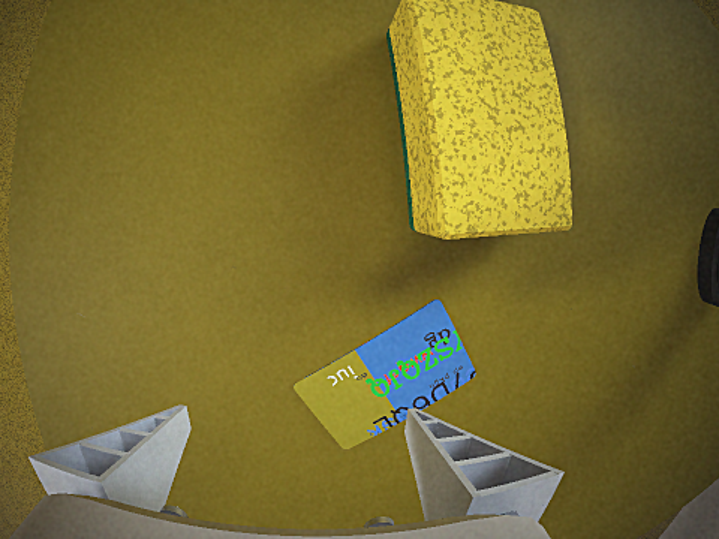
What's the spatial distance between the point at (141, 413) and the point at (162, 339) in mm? 56
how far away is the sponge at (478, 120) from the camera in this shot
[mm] 110
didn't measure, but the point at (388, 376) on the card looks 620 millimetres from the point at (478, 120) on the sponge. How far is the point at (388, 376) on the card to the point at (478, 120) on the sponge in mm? 126
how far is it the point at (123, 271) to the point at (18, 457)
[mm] 1908
